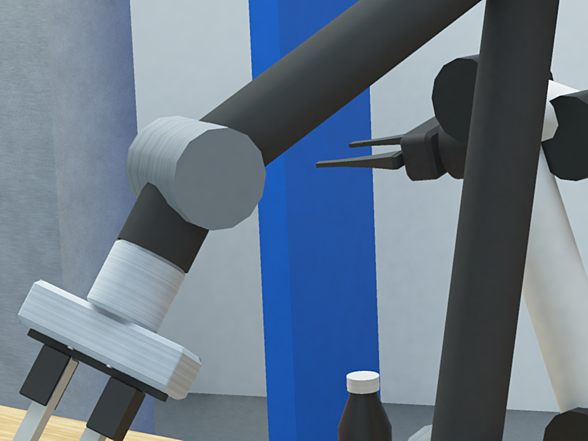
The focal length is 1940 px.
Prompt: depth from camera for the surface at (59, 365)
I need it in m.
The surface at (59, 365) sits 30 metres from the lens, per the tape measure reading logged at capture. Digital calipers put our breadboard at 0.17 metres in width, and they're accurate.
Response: 30 metres can't be right. It looks like about 1.42 metres.

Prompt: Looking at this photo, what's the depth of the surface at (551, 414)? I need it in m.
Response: 5.28 metres

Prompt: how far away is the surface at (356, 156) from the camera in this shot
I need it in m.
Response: 4.38 metres

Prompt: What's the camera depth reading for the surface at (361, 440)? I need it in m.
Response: 1.79 metres

